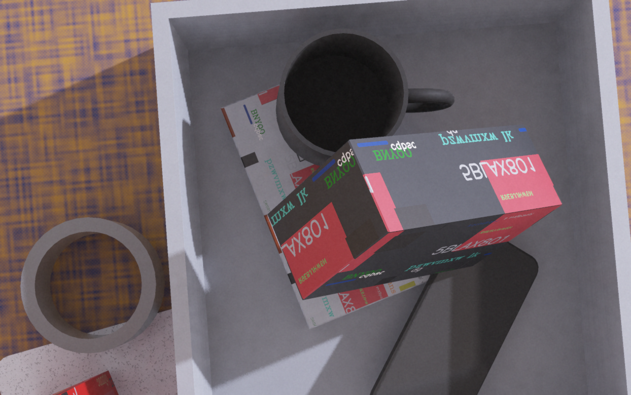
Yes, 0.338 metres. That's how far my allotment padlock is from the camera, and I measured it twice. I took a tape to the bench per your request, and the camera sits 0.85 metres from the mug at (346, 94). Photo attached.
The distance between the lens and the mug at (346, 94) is 0.85 metres.
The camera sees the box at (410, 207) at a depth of 0.689 metres.
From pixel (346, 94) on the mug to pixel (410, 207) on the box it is 0.183 metres.
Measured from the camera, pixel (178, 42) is 0.829 metres away.
